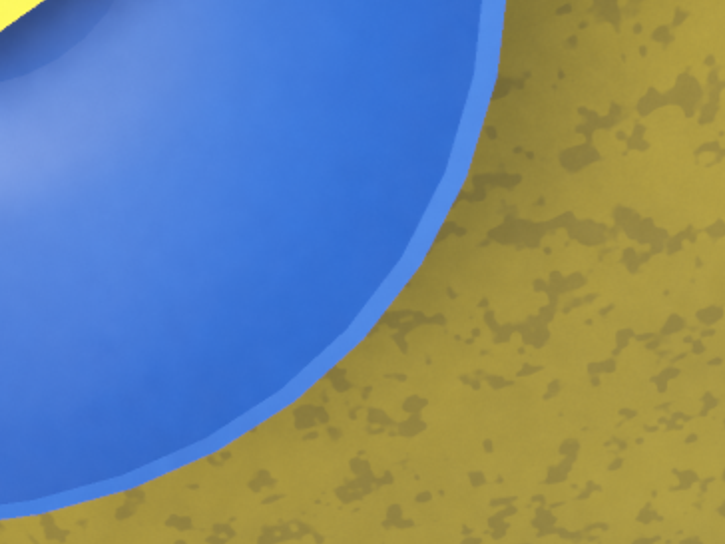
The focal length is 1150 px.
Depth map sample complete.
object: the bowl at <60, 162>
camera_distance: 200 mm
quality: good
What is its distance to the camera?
200 mm.
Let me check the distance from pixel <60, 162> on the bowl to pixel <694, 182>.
About 116 mm.
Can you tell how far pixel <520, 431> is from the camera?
About 247 mm.
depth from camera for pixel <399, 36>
About 162 mm.
